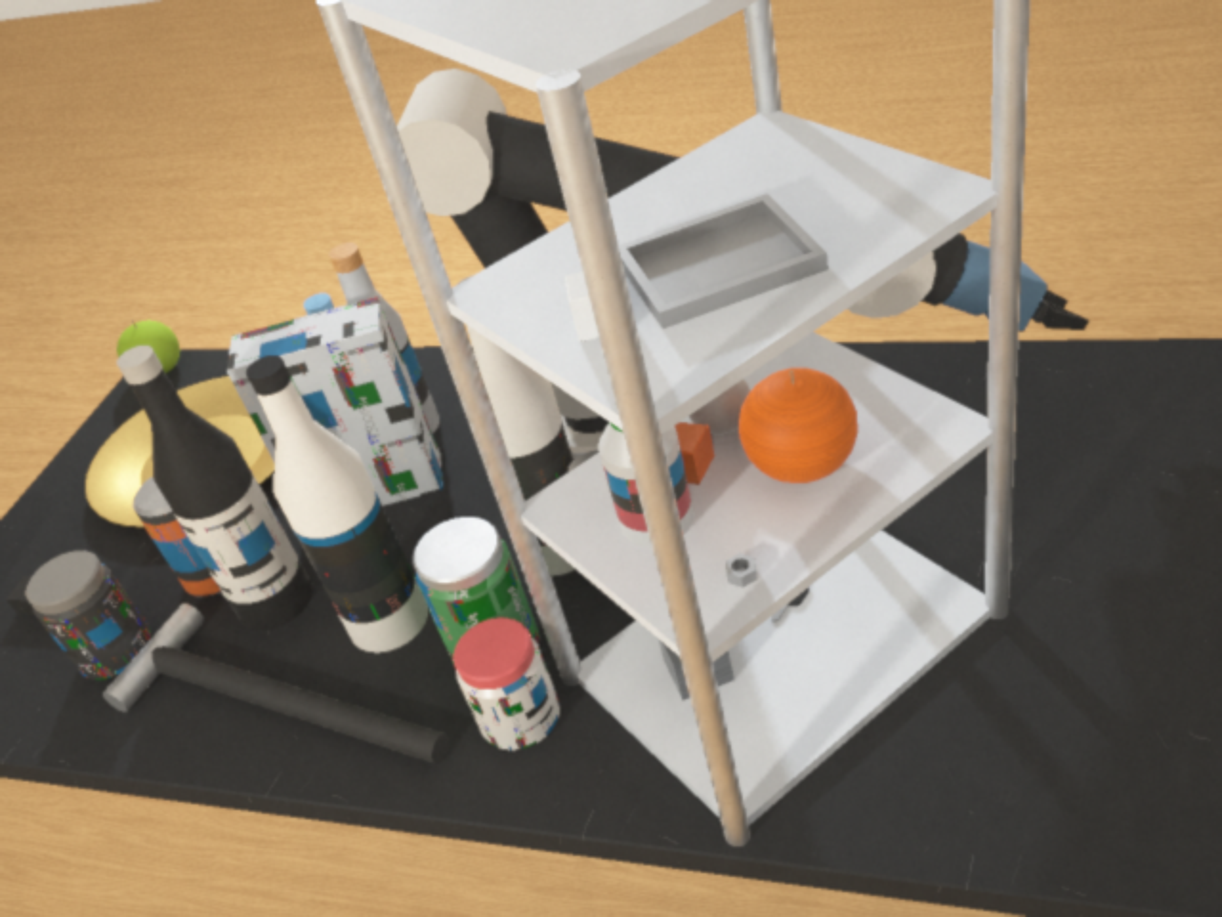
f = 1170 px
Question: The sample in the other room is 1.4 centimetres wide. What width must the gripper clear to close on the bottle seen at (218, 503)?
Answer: approx. 7.4 centimetres

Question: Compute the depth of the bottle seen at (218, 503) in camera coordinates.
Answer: approx. 101.9 centimetres

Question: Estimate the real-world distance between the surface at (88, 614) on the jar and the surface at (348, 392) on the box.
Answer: approx. 30.8 centimetres

